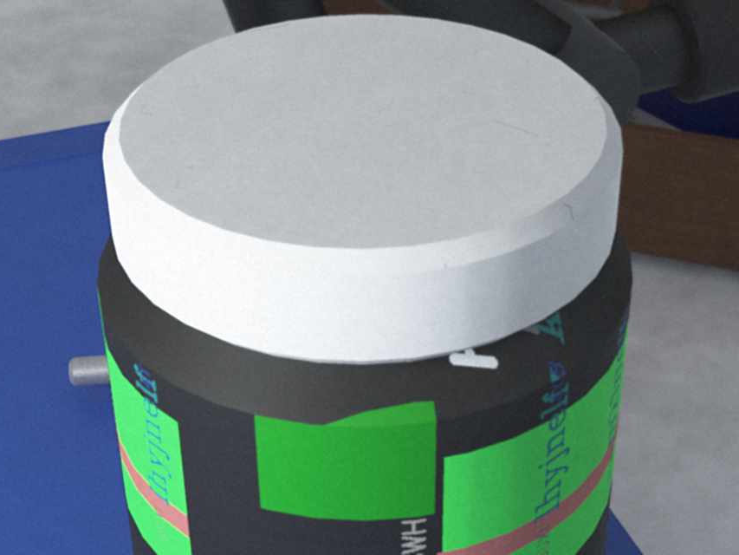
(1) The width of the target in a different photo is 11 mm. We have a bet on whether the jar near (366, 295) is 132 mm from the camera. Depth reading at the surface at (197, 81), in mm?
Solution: 191 mm
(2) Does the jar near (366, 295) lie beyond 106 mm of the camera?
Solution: yep
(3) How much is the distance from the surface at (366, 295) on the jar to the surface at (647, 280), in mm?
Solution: 1176 mm
